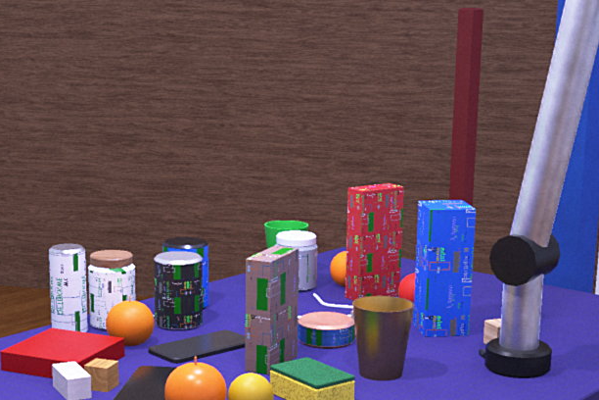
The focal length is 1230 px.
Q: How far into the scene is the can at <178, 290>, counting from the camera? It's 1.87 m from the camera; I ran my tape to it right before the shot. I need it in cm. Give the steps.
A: Distance from the camera ≈ 187.0 cm (from the question)
No estimate is needed, so the answer is 187.0 cm.
